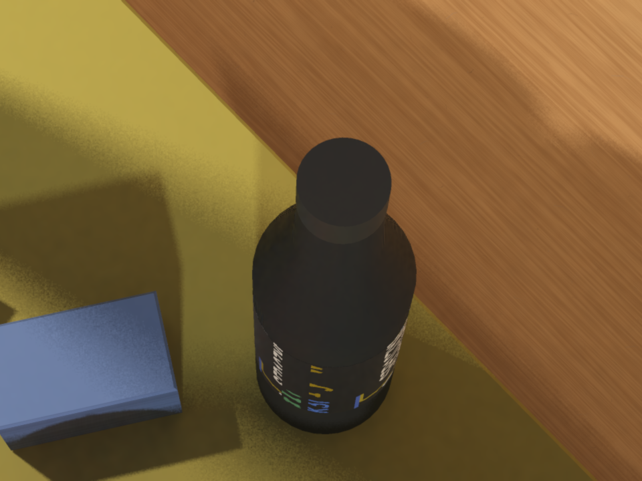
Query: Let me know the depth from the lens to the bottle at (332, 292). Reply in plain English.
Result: Around 60.1 cm.
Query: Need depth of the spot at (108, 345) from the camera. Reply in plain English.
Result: It's roughly 72.6 cm from the lens.
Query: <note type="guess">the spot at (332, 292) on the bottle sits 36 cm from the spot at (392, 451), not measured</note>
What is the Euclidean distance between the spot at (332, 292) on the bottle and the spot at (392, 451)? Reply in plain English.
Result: Just about 17.5 cm.
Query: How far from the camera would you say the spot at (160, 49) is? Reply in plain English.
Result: I'd say 81.6 cm.
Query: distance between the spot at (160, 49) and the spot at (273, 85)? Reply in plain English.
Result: About 43.5 cm, straight-line.
